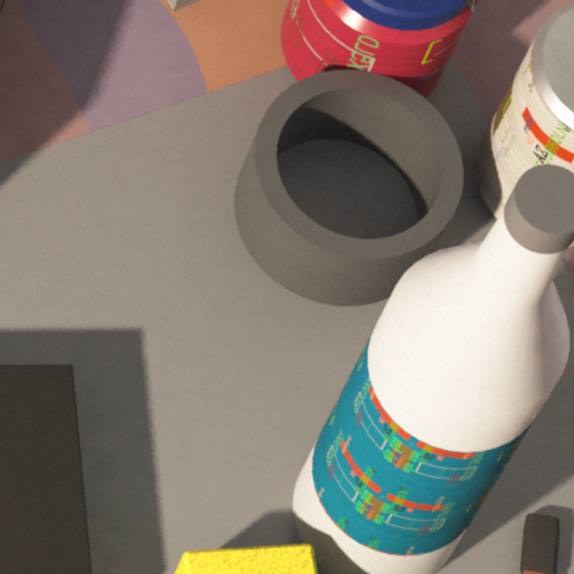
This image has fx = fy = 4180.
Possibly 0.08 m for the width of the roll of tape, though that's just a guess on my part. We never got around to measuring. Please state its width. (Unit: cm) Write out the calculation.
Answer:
Depth ≈ 186.3 cm
Edge pixels: (253, 141), (442, 235)
Span in the image = √((442 - 253)² + (235 - 141)²) = 211 px
True span = depth · span in the image / focal length = 186.3 · 211 / 4180 = 9.4 cm
